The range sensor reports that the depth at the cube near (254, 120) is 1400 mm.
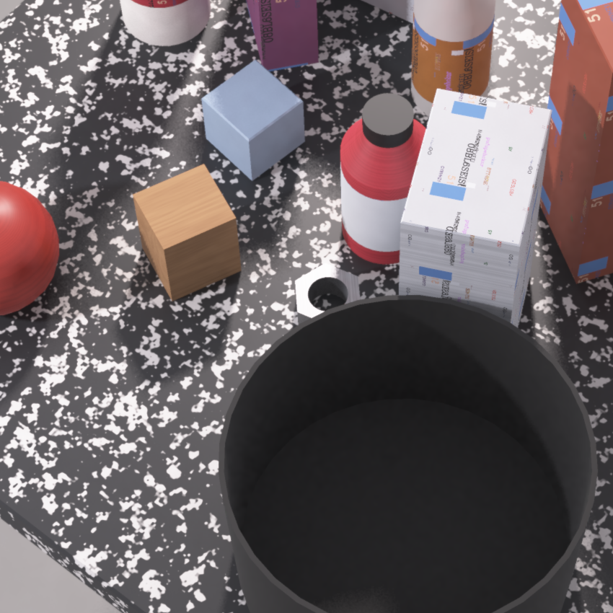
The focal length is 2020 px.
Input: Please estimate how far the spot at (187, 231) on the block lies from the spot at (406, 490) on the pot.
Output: ~223 mm.
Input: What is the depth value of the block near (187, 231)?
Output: ~1335 mm.
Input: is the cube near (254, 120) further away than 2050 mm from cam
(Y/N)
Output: N.
